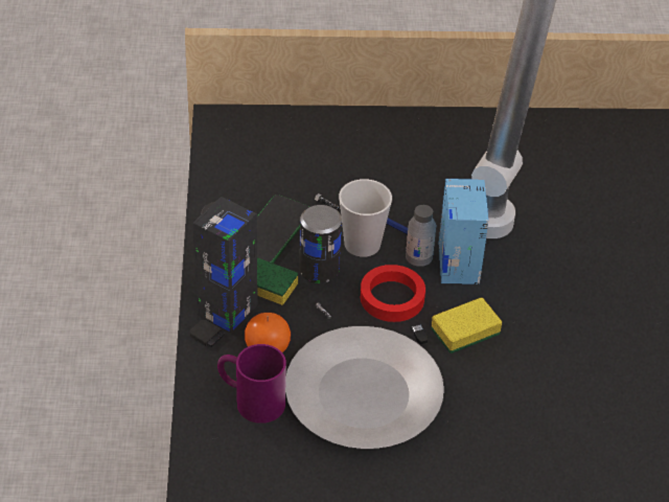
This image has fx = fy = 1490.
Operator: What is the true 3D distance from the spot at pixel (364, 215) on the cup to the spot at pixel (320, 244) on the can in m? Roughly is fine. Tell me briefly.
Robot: 0.1 metres or so.
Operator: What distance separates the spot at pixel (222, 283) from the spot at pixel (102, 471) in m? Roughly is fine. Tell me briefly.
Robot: approx 1.1 metres
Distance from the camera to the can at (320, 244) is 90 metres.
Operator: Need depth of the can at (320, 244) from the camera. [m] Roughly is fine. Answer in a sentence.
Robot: I think there's been a mix-up: it looks like 2.4 metres, not 90 metres.
